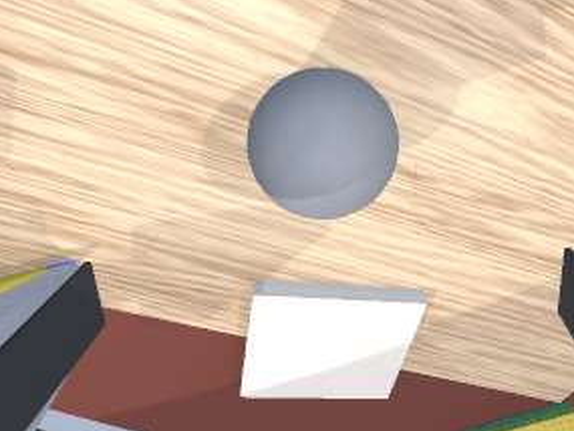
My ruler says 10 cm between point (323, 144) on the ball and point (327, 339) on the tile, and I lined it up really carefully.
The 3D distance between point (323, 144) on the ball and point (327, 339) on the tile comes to 10 cm.
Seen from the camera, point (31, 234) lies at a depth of 16 cm.
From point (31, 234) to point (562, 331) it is 19 cm.
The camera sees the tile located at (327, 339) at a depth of 18 cm.
